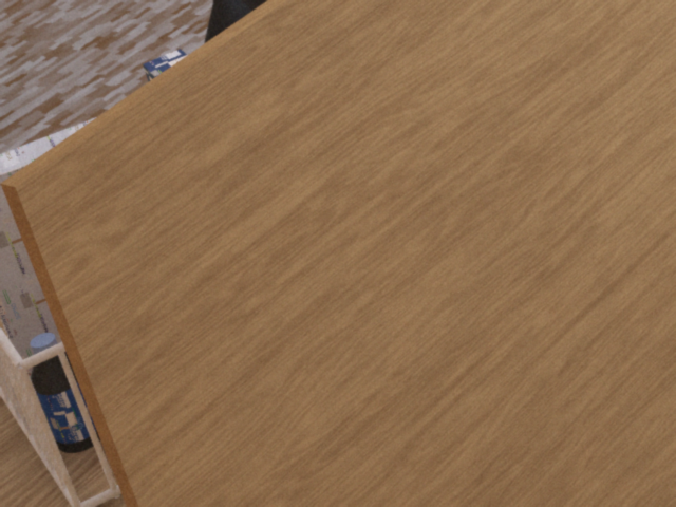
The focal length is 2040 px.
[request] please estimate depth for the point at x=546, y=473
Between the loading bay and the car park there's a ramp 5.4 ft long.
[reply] 7.5 ft
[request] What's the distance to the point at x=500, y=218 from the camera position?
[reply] 7.1 ft
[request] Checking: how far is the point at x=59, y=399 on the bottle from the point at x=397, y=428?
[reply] 1.6 ft
